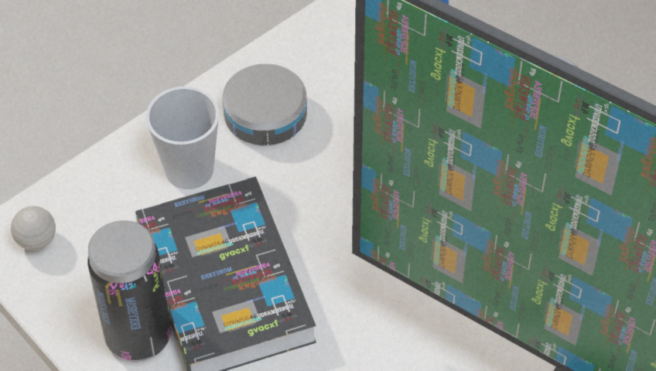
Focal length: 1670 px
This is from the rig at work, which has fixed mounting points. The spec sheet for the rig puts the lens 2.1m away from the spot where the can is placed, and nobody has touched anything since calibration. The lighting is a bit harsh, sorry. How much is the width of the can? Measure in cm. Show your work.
Distance ≈ 210.0 cm (from the question)
Endpoints: (223, 104), (306, 104)
Apparent span = 306 - 223 = 83 px
Actual span = distance * apparent span / focal length = 210.0 * 83 / 1670 = 10.4 cm
